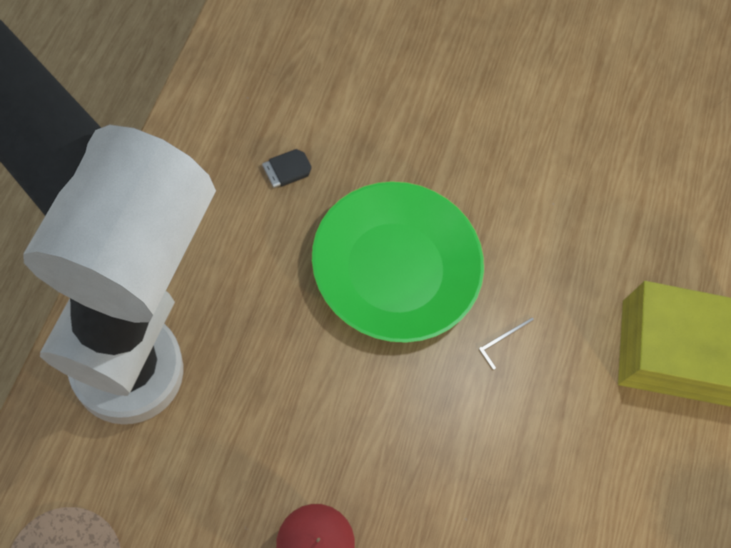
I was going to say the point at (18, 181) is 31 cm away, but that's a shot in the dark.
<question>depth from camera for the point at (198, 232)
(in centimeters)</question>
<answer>89.4</answer>
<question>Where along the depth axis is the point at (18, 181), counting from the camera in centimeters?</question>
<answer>51.9</answer>
